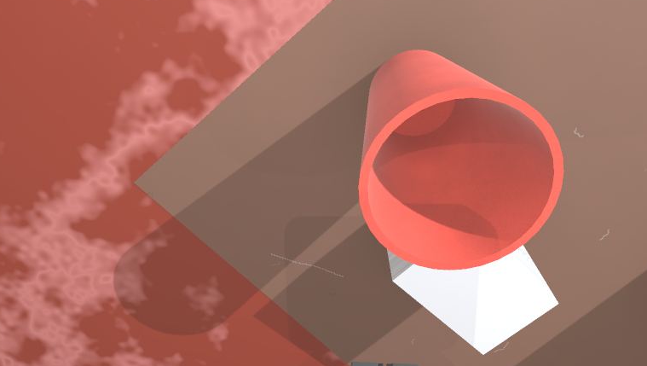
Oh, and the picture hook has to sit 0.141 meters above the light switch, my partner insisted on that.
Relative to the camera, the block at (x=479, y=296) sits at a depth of 0.231 meters.
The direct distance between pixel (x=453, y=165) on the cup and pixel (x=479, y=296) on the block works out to 0.063 meters.
